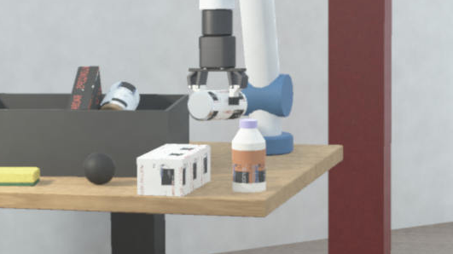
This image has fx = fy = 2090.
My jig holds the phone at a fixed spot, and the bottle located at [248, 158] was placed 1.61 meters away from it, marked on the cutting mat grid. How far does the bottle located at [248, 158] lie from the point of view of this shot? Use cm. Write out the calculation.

Depth = 161.0 cm, as given
No estimate is needed, so the answer is 161.0 cm.
